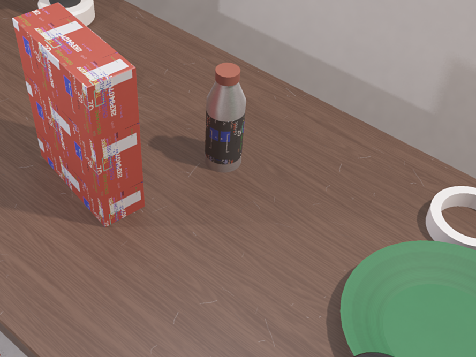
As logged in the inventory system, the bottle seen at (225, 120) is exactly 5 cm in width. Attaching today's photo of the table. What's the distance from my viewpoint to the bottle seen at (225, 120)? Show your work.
True span ≈ 5.0 cm (as stated)
Endpoints: (205, 116), (244, 119)
Span in the image = √((244 - 205)² + (119 - 116)²) = 39 px
Focal length ≈ 660 px
Distance from the camera = focal length × true span / span in the image = 660 × 5.0 / 39 = 84.6 cm
